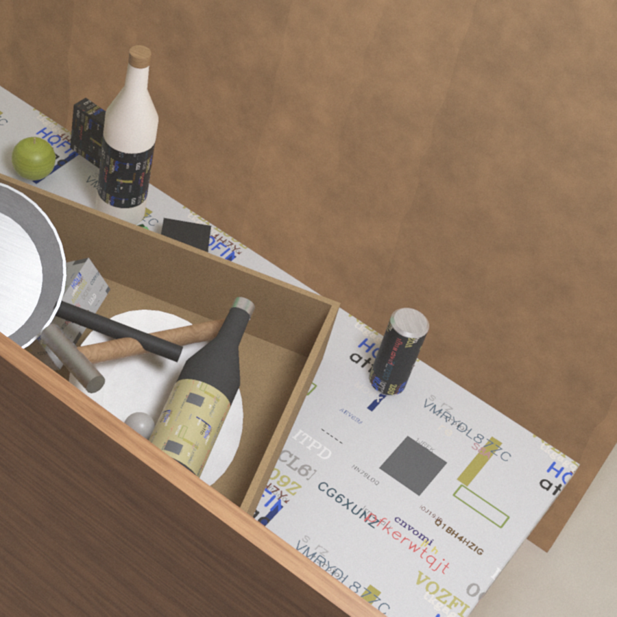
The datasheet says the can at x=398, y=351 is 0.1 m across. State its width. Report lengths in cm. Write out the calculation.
Actual size = 10.0 cm, as given
So the width is 10.0 cm.
